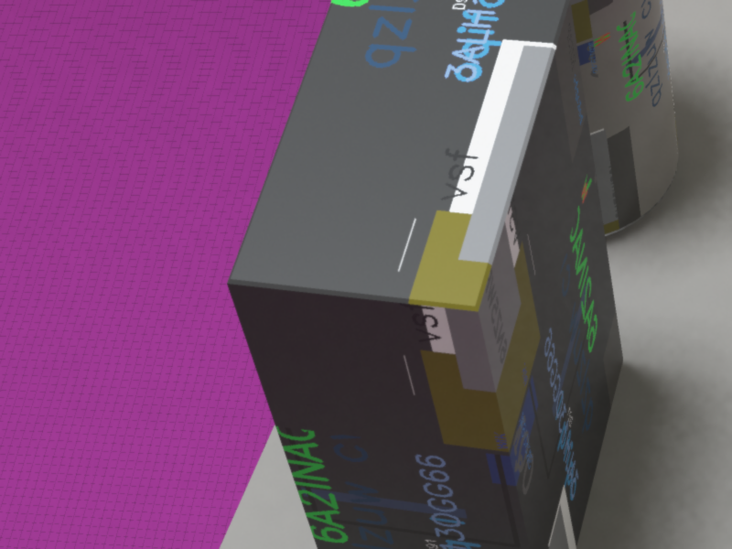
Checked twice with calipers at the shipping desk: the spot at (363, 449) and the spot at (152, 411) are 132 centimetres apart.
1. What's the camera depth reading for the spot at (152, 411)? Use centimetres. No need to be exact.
180
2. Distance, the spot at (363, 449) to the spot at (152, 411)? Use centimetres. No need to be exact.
132
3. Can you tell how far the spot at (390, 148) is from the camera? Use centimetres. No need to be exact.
47
